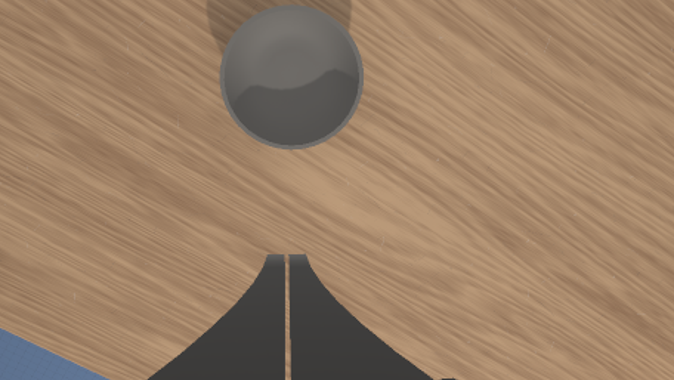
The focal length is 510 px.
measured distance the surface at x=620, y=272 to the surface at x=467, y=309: 12 centimeters.
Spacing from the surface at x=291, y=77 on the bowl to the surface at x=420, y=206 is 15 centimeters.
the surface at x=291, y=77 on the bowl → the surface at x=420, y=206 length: 15 centimeters.
